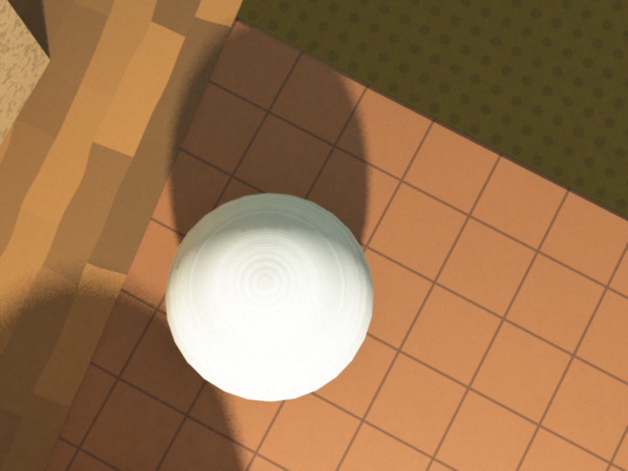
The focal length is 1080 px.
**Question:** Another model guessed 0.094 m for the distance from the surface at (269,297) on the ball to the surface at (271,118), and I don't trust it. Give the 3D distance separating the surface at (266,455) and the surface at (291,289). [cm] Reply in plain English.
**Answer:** Just about 7 centimeters.

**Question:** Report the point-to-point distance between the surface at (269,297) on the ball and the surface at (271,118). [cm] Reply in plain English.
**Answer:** I'd say 8.4 centimeters.

